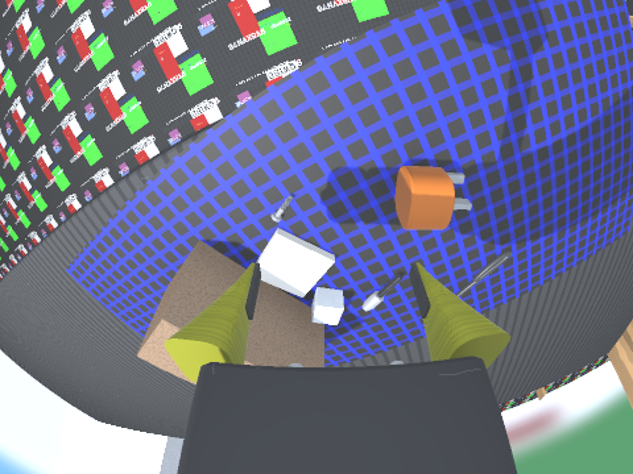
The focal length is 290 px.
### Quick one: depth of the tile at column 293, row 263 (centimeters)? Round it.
24 cm

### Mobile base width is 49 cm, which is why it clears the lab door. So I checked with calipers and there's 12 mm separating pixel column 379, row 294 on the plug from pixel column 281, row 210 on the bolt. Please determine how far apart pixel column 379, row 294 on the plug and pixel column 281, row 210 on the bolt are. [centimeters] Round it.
That 12 mm doesn't fit this picture. I'd estimate 12 cm.

